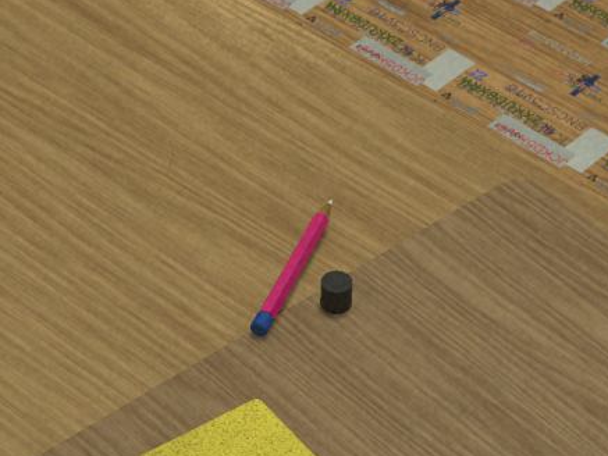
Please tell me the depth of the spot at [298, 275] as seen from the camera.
About 122 cm
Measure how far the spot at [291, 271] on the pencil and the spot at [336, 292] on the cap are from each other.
About 3.1 cm
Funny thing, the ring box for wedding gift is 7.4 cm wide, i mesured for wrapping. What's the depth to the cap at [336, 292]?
About 119.7 cm
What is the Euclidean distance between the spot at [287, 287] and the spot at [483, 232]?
About 11 cm
